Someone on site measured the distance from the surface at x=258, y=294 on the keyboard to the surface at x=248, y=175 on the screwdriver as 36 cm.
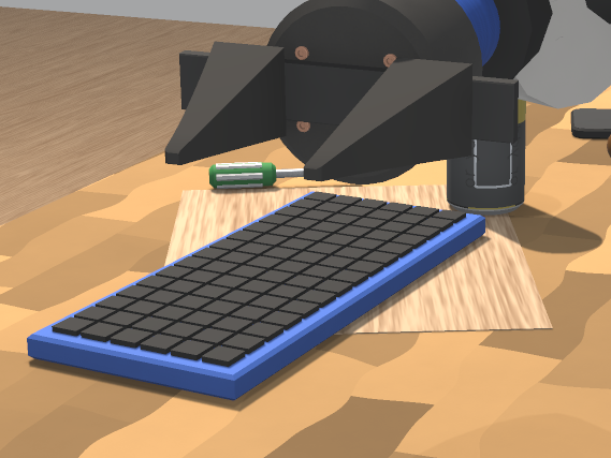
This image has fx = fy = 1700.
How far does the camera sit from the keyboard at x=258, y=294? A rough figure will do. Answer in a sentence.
The camera is separated from the keyboard at x=258, y=294 by 129 cm.
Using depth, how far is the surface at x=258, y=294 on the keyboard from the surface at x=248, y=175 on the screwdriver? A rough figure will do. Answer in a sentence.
The Euclidean distance from the surface at x=258, y=294 on the keyboard to the surface at x=248, y=175 on the screwdriver measures 36 cm.
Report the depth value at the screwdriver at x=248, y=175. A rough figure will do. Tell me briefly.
The screwdriver at x=248, y=175 is at a depth of 164 cm.
